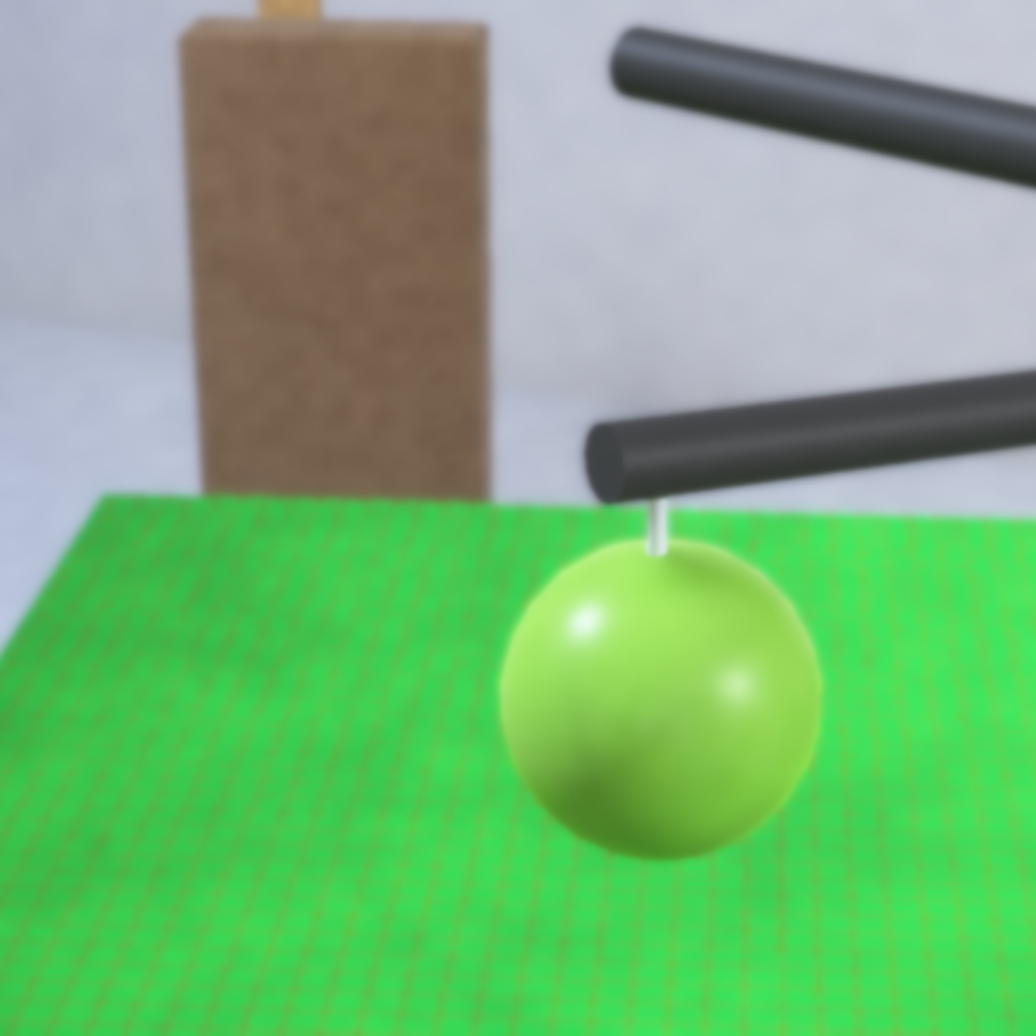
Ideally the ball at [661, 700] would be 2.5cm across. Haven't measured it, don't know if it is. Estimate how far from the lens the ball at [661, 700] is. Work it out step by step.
Physical size ≈ 4.1 cm
Endpoints: (501, 699), (821, 699)
Size in pixels = 821 - 501 = 320 px
Focal length ≈ 2690 px
Distance = focal length × physical size / size in pixels = 2690 × 4.1 / 320 = 34.5 cm
